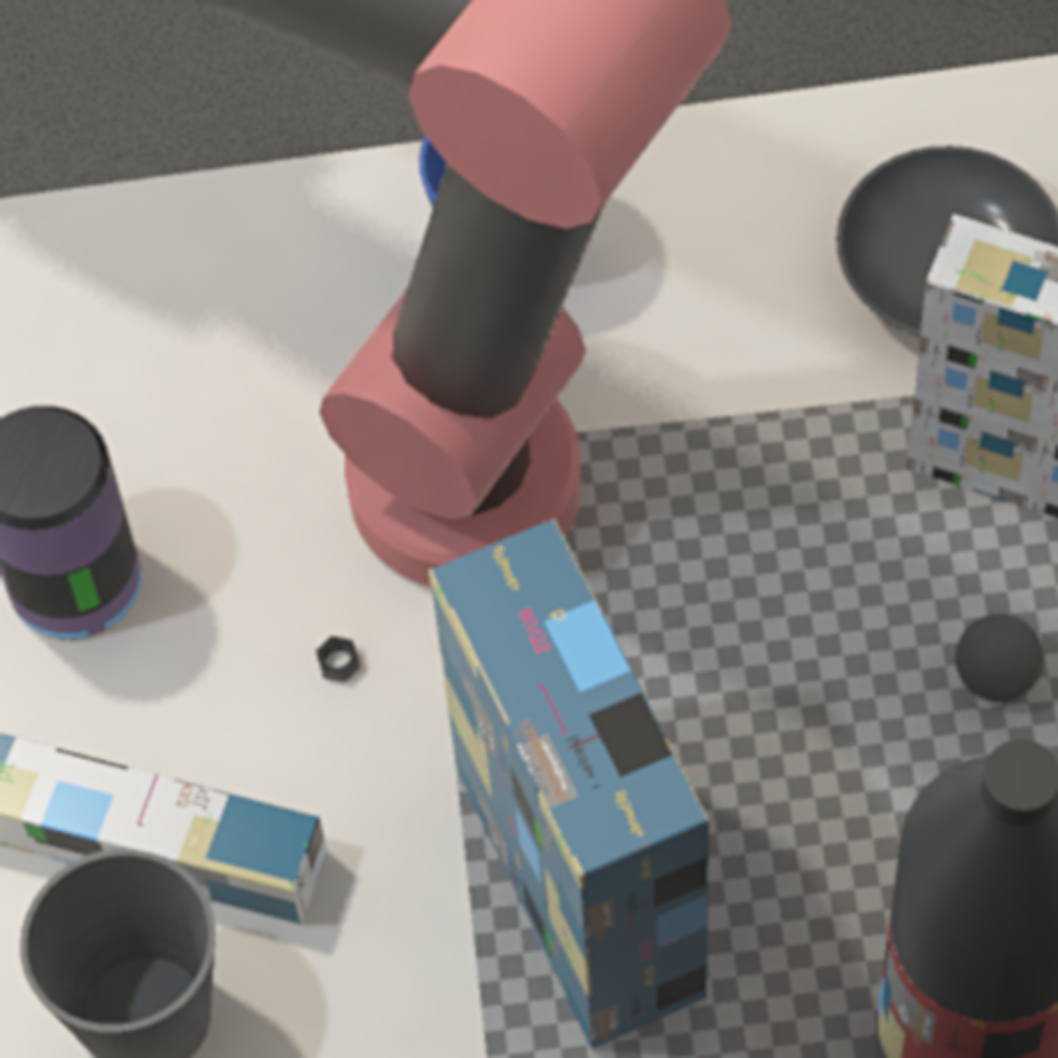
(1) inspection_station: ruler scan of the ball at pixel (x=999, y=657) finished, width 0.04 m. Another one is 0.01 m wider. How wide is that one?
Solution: 0.05 m
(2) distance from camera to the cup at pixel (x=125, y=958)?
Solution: 1.66 m
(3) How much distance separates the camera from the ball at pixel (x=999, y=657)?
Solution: 1.7 m
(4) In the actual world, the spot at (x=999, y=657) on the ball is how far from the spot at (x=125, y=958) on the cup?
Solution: 0.42 m
